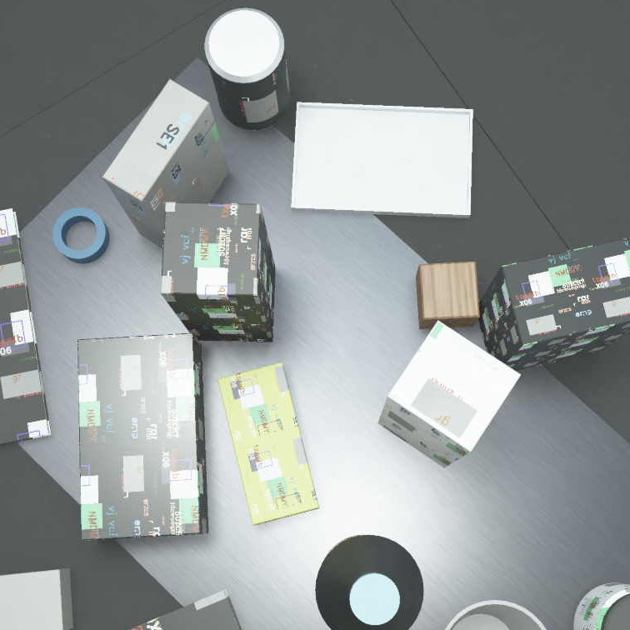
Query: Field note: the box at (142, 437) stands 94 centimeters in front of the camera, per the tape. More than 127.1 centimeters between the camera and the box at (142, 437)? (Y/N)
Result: N
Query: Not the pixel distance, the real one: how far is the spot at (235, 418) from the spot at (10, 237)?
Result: 26.3 centimeters
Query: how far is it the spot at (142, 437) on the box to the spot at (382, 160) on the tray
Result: 33.2 centimeters
